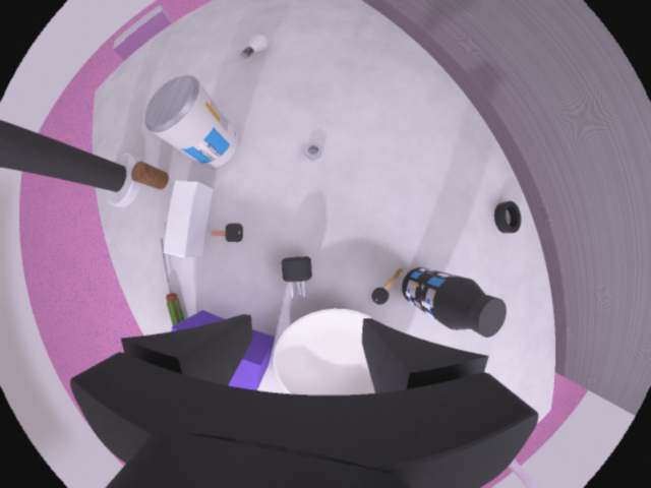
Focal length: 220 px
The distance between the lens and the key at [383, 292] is 25.6 cm.
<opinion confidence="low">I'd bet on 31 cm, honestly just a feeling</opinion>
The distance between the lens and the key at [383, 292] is 25.6 cm.
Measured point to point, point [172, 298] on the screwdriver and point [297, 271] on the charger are 18.4 cm apart.
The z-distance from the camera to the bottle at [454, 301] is 15.1 cm.
